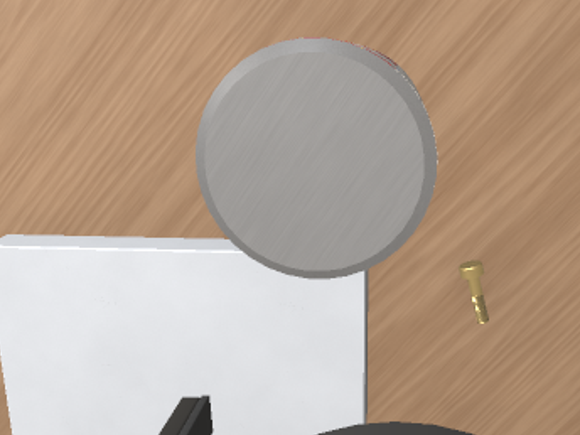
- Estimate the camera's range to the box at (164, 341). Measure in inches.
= 13
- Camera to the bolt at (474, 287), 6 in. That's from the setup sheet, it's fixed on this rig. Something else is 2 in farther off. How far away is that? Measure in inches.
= 8
